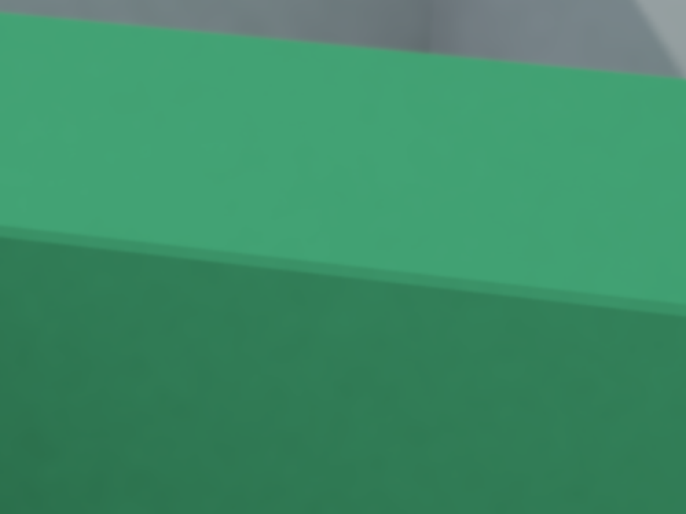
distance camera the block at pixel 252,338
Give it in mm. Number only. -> 254
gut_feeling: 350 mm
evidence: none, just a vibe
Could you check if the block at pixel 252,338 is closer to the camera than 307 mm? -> yes
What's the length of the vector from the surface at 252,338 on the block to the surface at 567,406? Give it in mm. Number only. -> 38
